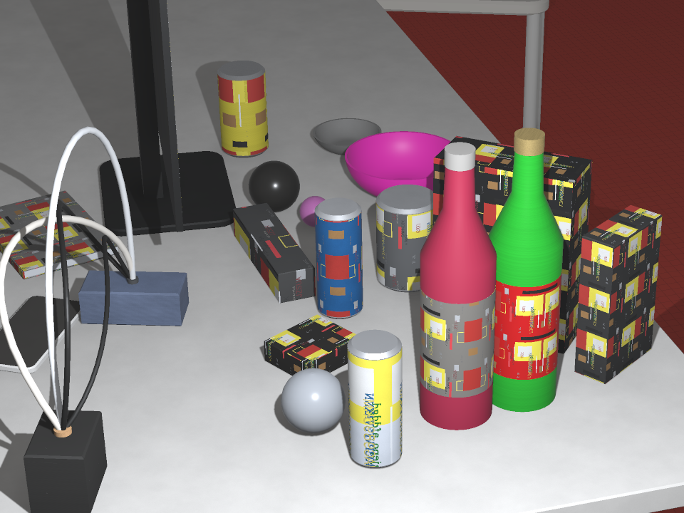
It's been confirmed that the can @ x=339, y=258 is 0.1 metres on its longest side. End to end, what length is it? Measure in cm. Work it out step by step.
Physical size ≈ 10.0 cm, as given
No estimate is needed, so the answer is 10.0 cm.
